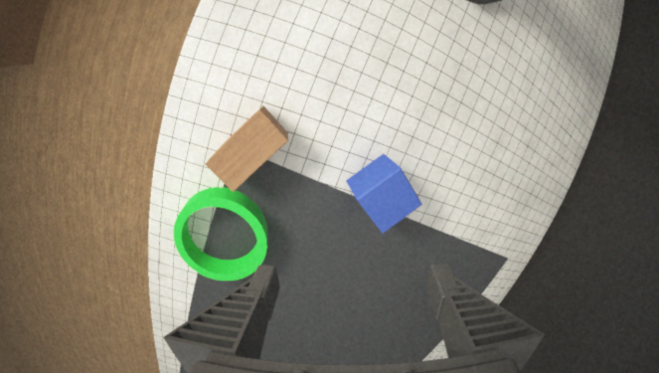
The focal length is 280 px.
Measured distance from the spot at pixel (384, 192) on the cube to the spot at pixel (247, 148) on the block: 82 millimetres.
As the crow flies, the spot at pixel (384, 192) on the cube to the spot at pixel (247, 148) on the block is 82 millimetres.
